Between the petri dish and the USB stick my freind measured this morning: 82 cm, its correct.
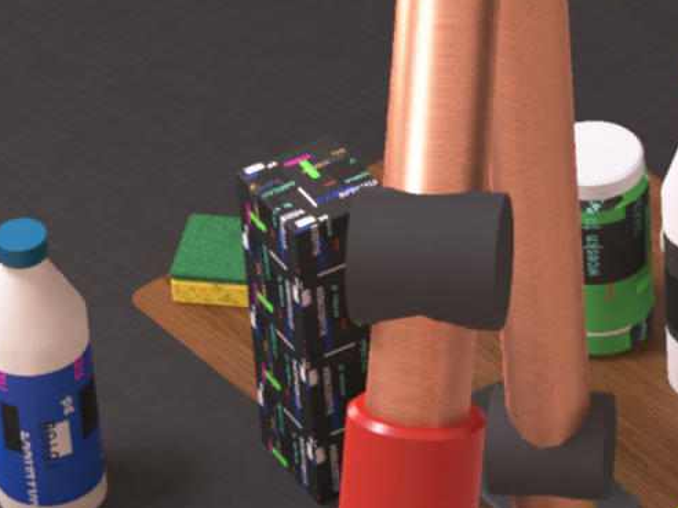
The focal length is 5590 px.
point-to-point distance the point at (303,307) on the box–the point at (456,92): 74 cm
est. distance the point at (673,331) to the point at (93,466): 35 cm
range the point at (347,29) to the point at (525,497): 63 cm
